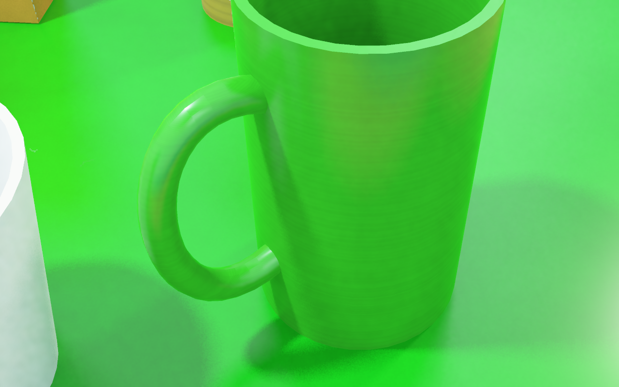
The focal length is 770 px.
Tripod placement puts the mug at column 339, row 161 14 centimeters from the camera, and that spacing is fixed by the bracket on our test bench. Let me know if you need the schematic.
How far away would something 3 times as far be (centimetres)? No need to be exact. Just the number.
42

